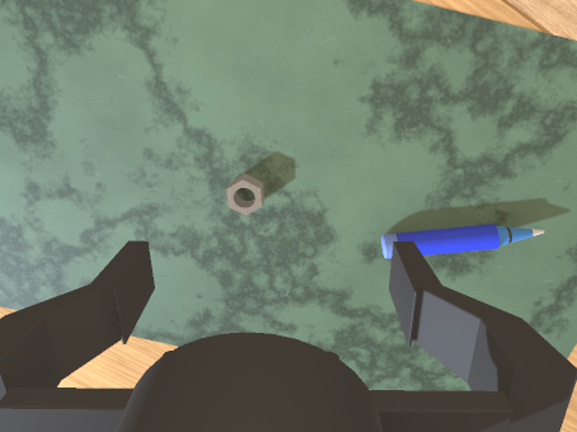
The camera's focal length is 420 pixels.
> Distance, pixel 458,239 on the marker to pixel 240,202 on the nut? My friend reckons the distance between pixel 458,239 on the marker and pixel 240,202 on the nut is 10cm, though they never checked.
around 12cm
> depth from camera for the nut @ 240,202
around 24cm
